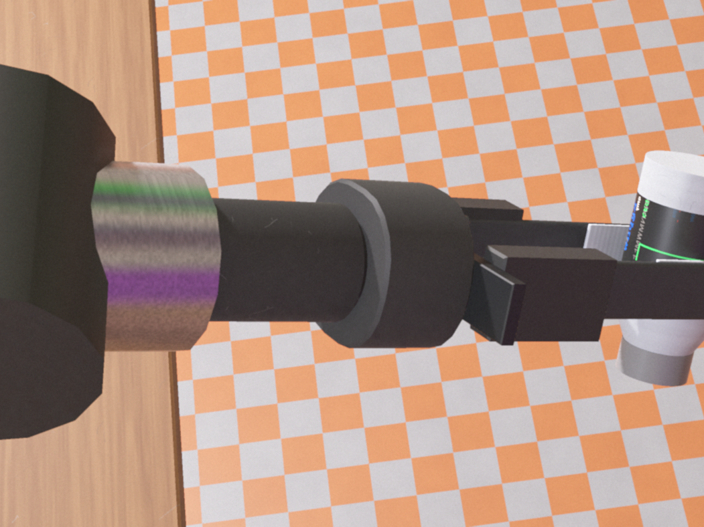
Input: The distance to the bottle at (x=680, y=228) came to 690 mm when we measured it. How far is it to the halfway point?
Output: 345 mm
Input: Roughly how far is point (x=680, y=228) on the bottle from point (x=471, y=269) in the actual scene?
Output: 107 mm
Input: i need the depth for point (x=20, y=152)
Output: 551 mm
